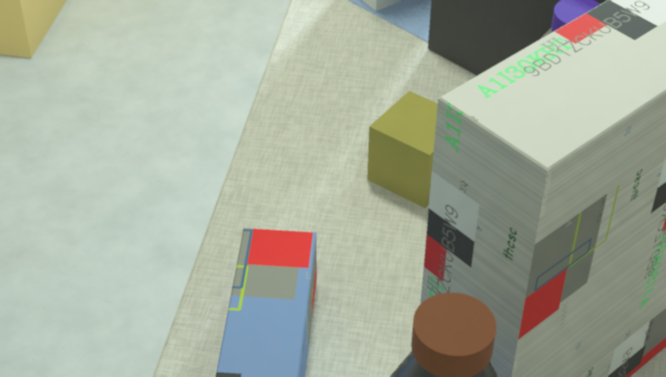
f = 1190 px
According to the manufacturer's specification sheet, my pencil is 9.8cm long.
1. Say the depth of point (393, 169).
About 71.5cm.
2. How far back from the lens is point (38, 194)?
About 193.8cm.
